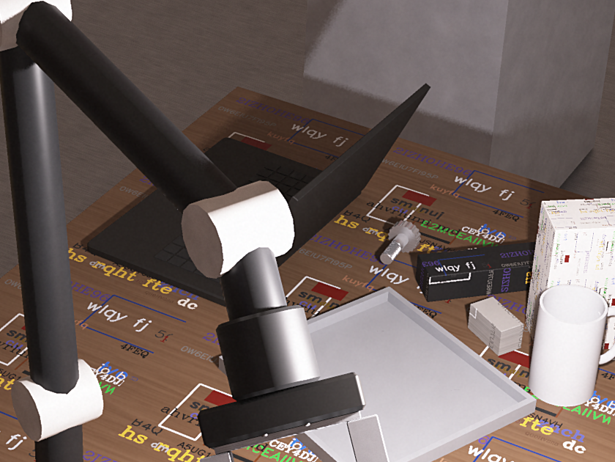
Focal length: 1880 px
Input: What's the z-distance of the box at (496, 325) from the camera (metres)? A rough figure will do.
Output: 2.1m.
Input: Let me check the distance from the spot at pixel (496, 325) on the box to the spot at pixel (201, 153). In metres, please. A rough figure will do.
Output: 0.7m.
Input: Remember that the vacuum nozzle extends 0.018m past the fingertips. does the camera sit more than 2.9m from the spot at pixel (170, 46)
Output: Yes.
